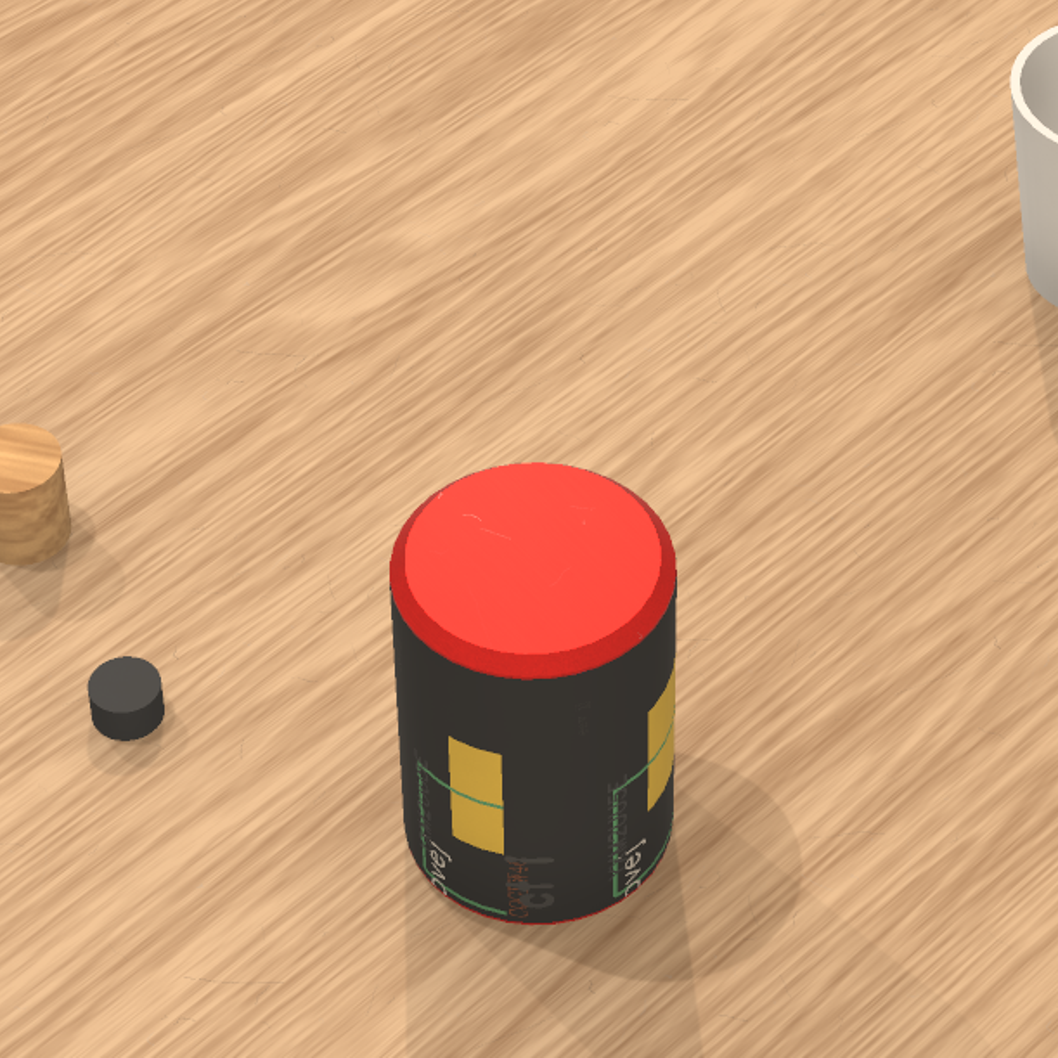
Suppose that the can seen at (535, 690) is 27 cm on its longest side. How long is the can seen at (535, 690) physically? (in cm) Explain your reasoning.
Real span = 27.0 cm, as given
So the length is 27.0 cm.
